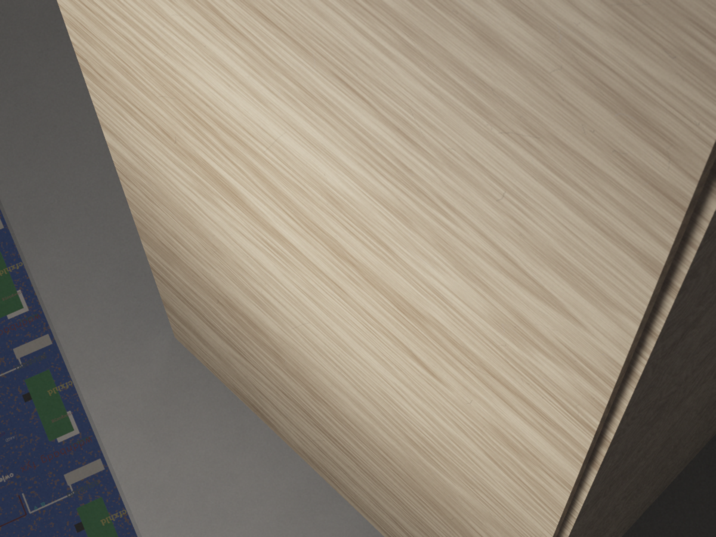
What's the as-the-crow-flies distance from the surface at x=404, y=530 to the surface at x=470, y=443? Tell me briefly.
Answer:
roughly 7.3 in
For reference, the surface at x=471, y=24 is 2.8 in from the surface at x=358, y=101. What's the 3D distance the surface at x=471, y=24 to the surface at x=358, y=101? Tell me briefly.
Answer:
Straight line: 2.8 in.
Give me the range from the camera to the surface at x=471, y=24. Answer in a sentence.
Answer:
The camera is 10.9 in from the surface at x=471, y=24.
